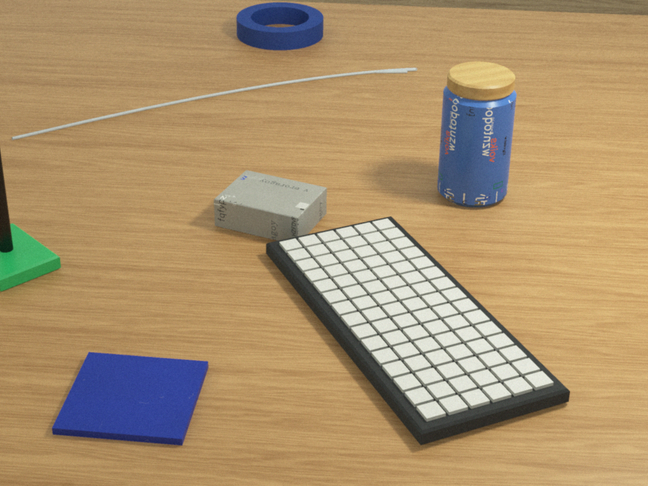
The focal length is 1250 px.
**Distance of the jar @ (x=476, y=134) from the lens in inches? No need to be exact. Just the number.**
47

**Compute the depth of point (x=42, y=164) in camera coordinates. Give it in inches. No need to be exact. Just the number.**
52

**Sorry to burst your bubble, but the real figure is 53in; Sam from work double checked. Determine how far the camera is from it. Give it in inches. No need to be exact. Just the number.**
53

